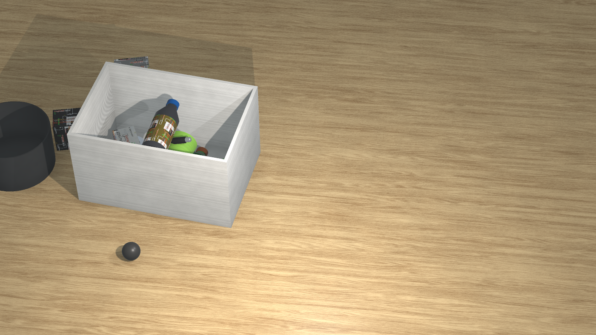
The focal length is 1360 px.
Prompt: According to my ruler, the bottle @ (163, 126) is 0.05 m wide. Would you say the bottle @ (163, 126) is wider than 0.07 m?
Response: No.

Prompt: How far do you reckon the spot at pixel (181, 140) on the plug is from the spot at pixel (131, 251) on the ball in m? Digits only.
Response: 0.25

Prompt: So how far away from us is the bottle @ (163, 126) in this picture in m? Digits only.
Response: 2.76

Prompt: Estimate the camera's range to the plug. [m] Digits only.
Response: 2.78

